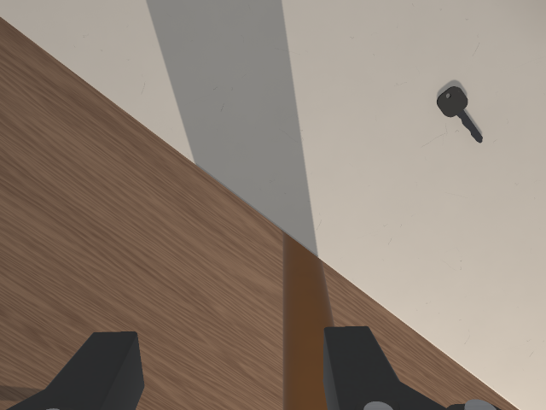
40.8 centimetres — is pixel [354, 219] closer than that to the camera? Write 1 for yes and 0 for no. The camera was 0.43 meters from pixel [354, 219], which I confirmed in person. 0
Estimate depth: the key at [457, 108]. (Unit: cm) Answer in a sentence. The distance between the lens and the key at [457, 108] is 39.2 centimetres.
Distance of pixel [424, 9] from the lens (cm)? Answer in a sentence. Pixel [424, 9] sits 37.1 centimetres from the camera.
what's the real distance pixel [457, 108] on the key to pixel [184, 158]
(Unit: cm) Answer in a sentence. From pixel [457, 108] on the key to pixel [184, 158] it is 97.7 centimetres.
